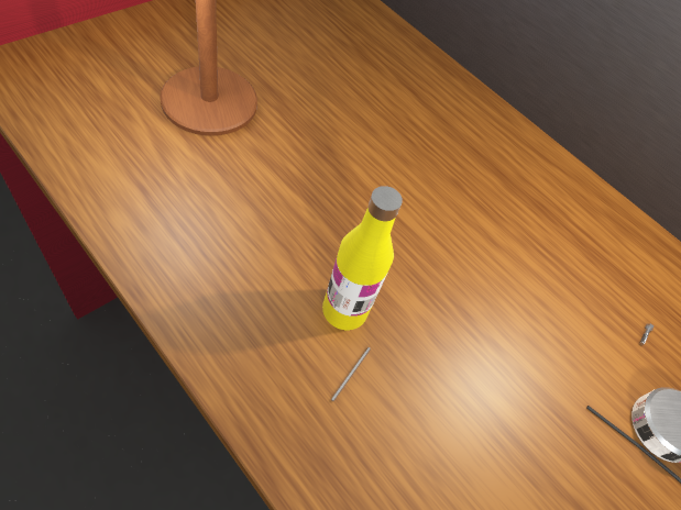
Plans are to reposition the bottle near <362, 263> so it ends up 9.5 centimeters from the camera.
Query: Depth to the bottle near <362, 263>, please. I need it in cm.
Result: About 57.8 centimeters.
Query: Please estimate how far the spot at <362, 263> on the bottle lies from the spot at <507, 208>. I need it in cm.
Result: The distance is about 37.9 centimeters.
